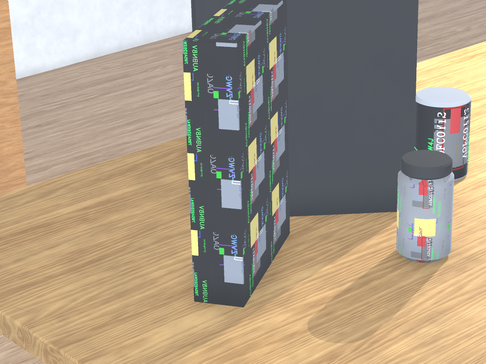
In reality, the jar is 0.06 meters wide.
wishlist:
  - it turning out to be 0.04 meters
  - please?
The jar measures 0.06 meters across.
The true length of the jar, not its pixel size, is 0.13 meters.
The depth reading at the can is 1.57 meters.
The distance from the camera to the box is 1.23 meters.
